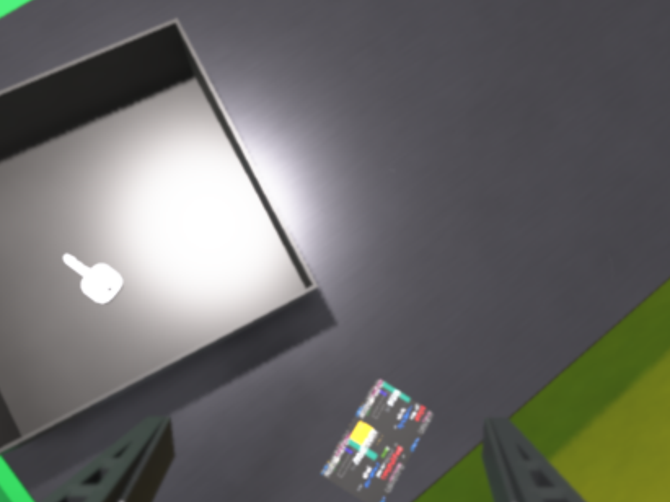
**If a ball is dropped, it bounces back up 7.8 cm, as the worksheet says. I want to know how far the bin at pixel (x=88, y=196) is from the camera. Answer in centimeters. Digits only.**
48.9

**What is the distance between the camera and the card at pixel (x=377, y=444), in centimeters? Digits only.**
48.4

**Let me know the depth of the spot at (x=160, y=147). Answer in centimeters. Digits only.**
49.9

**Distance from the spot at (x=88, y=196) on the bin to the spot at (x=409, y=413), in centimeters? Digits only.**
30.6

